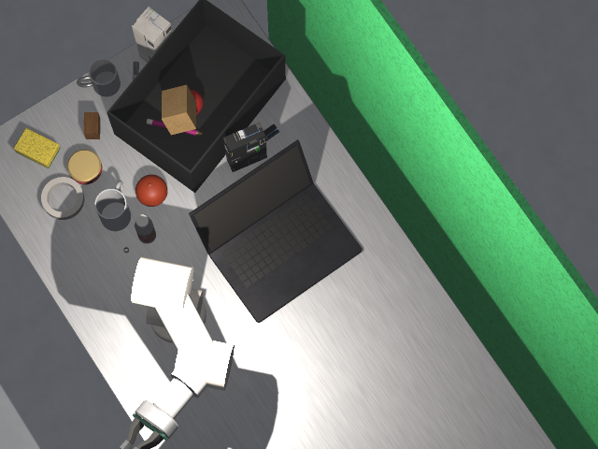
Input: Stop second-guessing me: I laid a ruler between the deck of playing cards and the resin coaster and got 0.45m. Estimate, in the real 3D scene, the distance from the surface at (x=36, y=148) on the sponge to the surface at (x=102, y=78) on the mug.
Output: 0.25m
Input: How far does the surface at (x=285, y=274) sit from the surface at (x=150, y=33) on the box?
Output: 0.68m
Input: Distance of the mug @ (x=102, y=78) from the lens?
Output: 4.16m
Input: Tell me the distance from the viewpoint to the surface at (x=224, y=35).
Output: 4.16m
